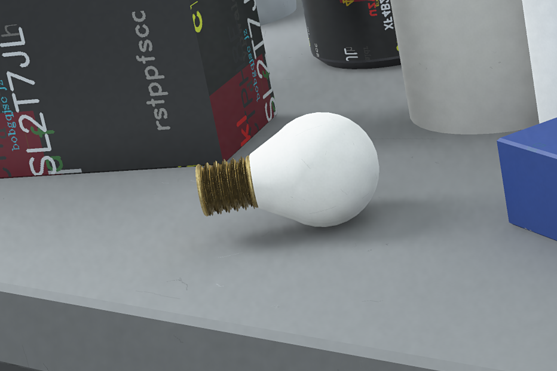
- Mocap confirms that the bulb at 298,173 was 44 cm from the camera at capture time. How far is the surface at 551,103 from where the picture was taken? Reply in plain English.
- It's 46.9 cm away.
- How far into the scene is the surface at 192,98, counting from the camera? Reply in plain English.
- Depth: 52.7 cm.
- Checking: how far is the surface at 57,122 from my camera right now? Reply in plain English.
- The depth is 55 cm.
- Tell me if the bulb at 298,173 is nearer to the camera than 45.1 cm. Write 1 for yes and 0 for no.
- 1
